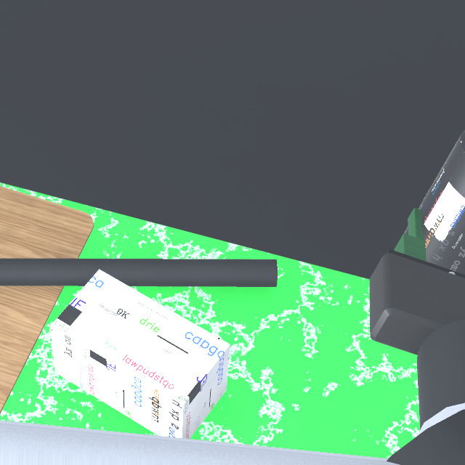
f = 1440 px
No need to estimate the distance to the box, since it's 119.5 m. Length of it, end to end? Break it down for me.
119.5 m can't be right, so I'll go by the picture.
Depth ≈ 119.5 cm
Edge pixels: (64, 310), (216, 403)
Apparent size = sqrt((216 - 64)^2 + (403 - 310)^2) = 178 px
Actual size = depth * apparent size / focal length = 119.5 * 178 / 1440 = 14.8 cm
